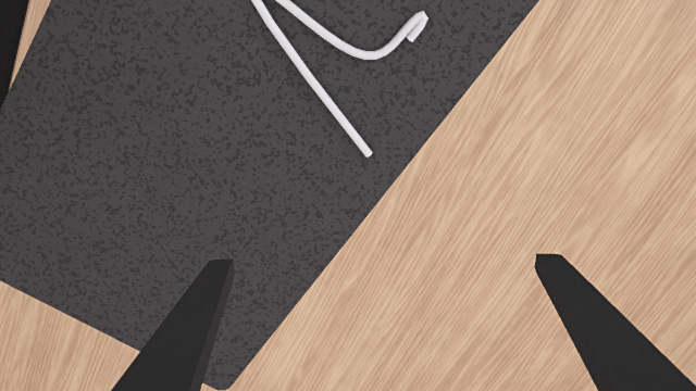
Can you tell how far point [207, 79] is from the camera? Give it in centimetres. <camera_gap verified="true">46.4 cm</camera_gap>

46.4 cm

